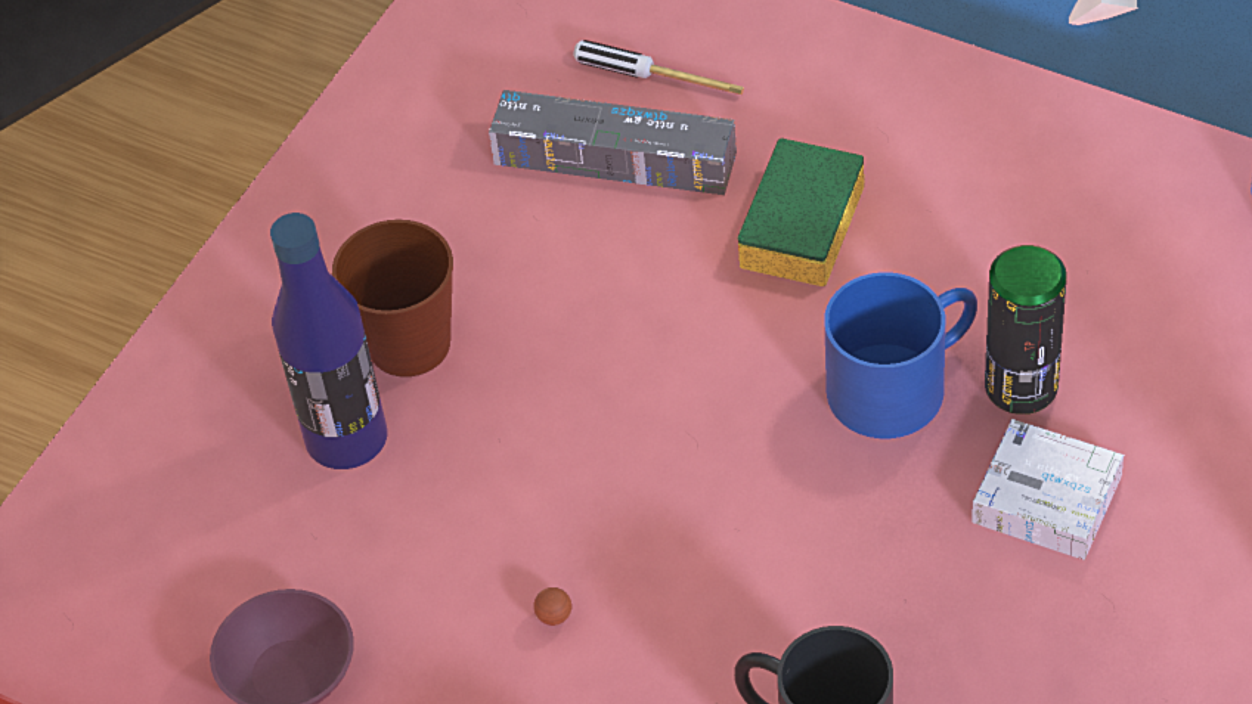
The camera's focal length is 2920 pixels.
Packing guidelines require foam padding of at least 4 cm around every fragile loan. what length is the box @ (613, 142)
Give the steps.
Distance: about 221.1 cm
Opposite edges: (491, 126), (734, 158)
Apparent span = sqrt((734 - 491)^2 + (158 - 126)^2) = 245 px
True span = distance * apparent span / focal length = 221.1 * 245 / 2920 = 18.6 cm
